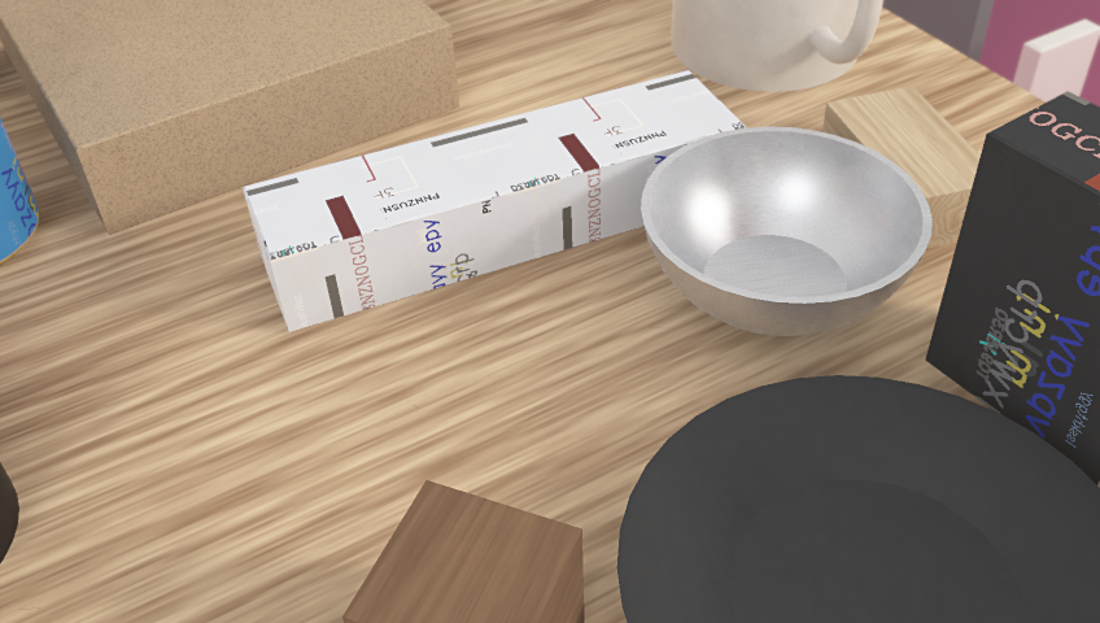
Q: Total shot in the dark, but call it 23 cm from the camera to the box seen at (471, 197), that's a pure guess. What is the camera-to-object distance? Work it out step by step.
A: Actual size ≈ 5.7 cm
Edges: (484, 123), (522, 261)
Size in the image = √((522 − 484)² + (261 − 123)²) = 143 px
Focal length ≈ 1130 px
Distance from the camera = focal length × actual size ÷ size in the image = 1130 × 5.7 ÷ 143 = 45.0 cm
